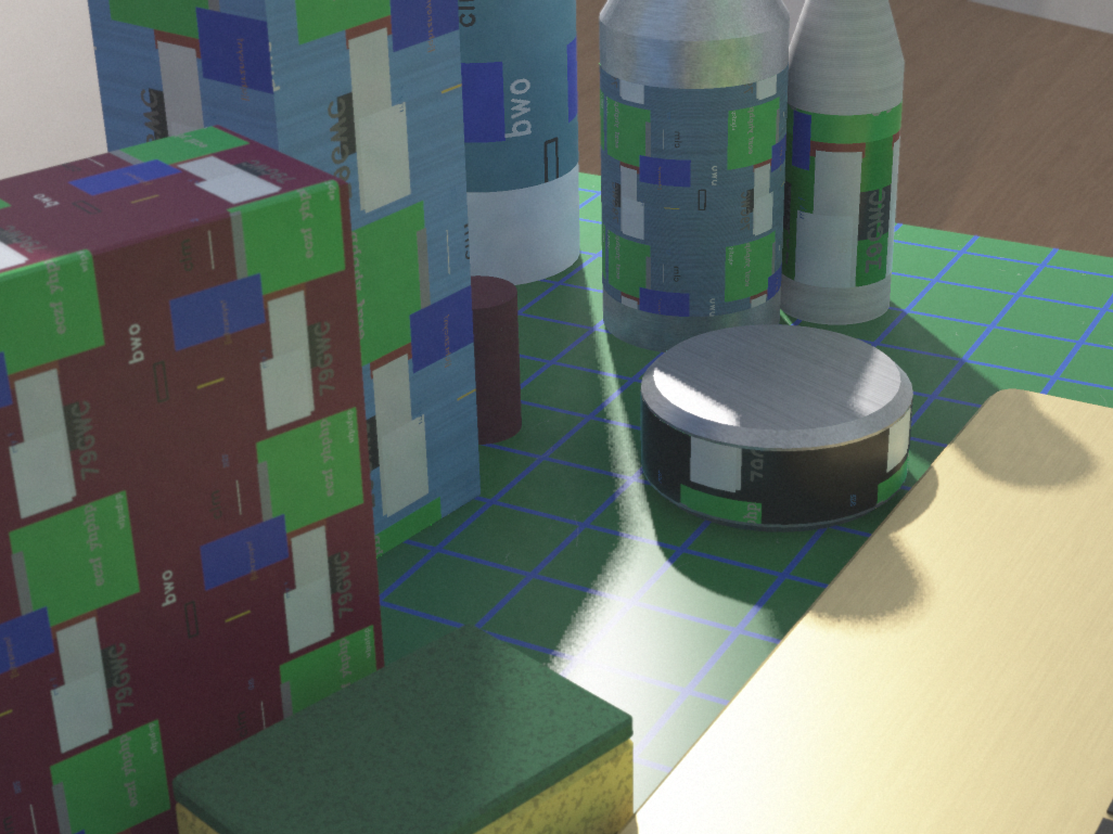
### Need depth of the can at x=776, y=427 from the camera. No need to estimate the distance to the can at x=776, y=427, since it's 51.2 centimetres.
From what you told me, 51.2 centimetres.

